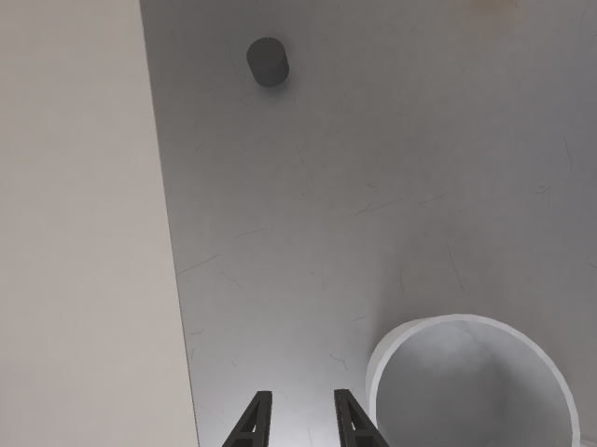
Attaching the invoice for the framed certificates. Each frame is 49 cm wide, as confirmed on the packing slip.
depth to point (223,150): 33 cm
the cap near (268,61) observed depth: 32 cm
